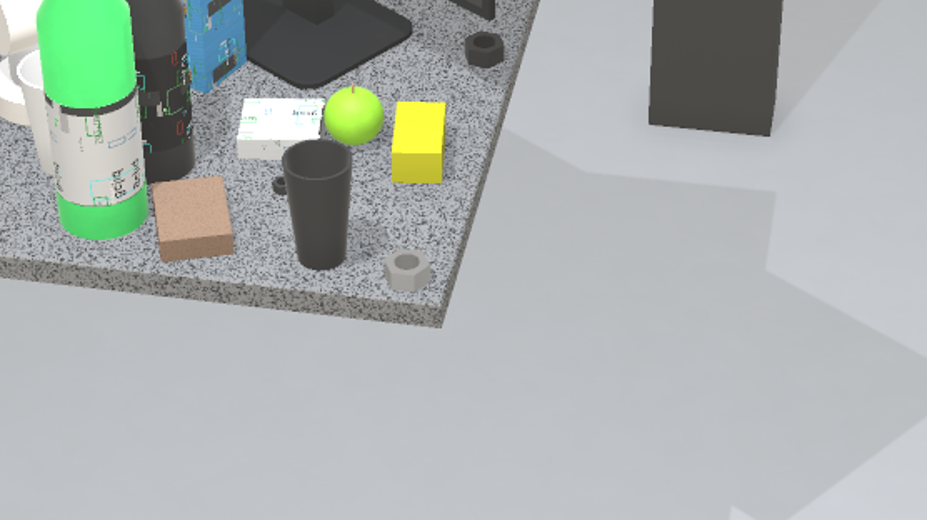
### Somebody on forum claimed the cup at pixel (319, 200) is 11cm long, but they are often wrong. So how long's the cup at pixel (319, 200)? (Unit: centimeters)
I'd say 12cm.

